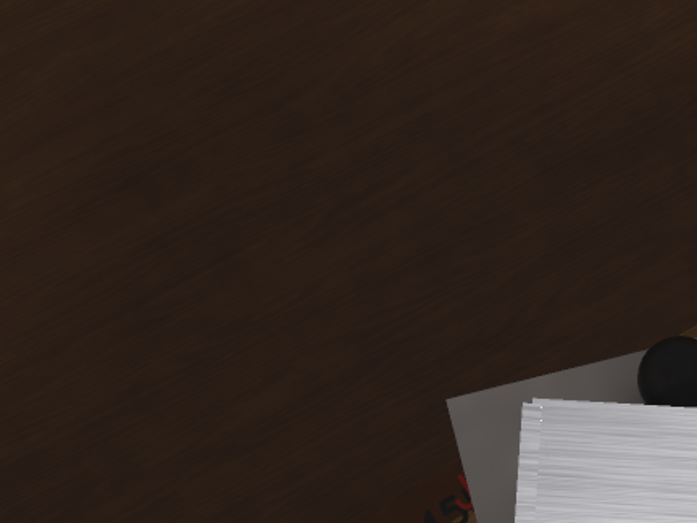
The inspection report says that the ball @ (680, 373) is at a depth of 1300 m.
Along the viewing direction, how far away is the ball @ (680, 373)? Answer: 1300 m can't be right. It looks like about 1262 mm.
